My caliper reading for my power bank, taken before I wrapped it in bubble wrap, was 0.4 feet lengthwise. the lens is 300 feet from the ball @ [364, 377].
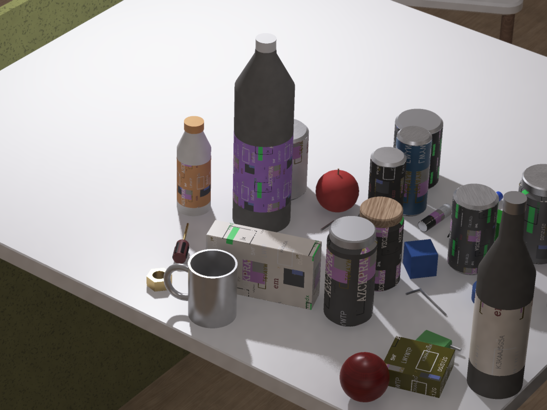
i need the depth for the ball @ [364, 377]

Roughly 8.5 feet. The 300 feet figure must have the wrong number or unit.

